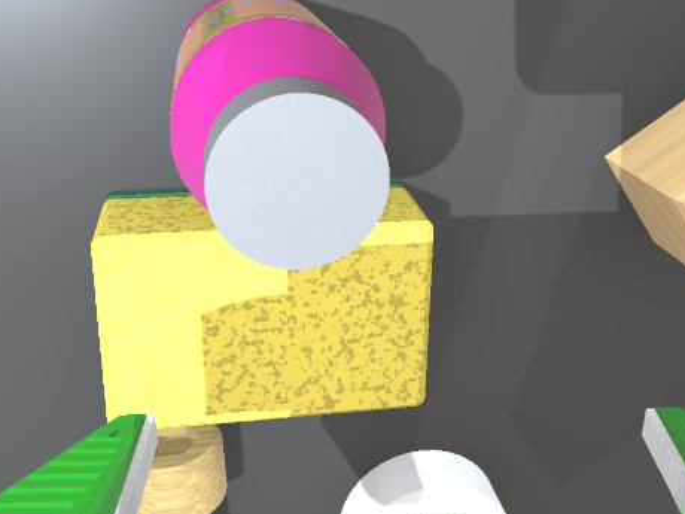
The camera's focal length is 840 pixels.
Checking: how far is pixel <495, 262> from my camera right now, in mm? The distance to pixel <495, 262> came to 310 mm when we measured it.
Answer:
310 mm
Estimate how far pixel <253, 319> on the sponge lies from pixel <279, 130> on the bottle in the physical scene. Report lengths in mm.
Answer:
112 mm
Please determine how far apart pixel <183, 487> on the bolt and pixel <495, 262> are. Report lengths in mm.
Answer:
134 mm
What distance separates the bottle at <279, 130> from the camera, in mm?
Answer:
152 mm
